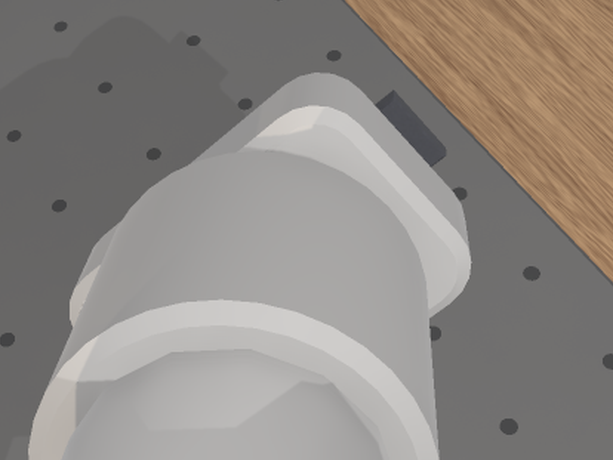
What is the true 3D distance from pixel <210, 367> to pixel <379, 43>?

324 mm

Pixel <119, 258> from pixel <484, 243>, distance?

233 mm

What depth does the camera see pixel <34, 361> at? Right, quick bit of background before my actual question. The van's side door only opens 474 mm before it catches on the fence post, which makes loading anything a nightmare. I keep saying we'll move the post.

446 mm

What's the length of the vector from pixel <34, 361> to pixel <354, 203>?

218 mm

